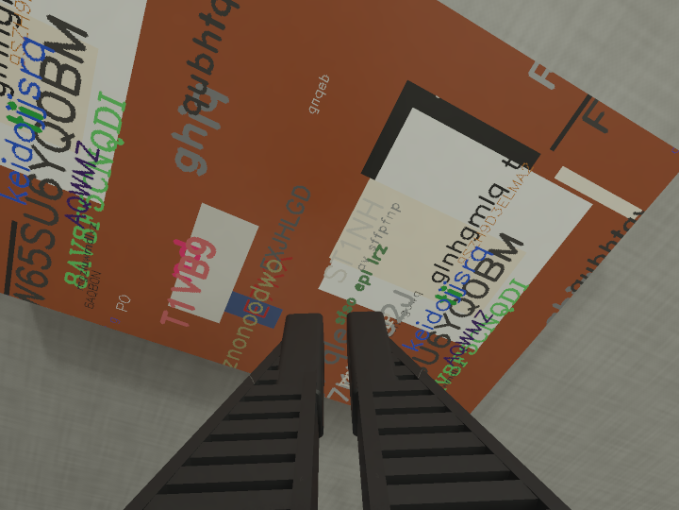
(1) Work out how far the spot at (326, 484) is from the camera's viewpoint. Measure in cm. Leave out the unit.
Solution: 25.2
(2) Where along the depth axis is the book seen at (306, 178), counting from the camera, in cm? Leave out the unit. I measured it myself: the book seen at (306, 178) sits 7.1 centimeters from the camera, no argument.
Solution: 7.1
